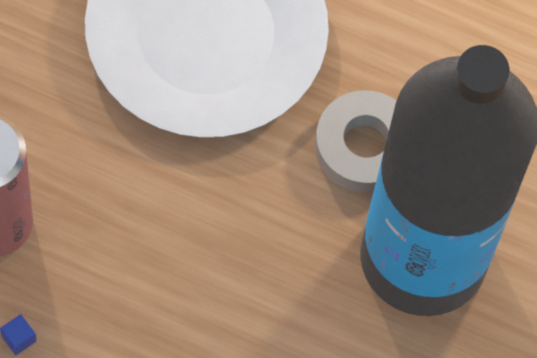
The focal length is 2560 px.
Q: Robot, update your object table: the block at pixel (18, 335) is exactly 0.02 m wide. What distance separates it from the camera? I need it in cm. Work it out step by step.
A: Actual span = 2.0 cm (as stated)
Edges: (6, 343), (30, 326)
Span in the image = sqrt((30 - 6)^2 + (343 - 326)^2) = 29 px
Distance = focal length * actual span / span in the image = 2560 * 2.0 / 29 = 176.6 cm
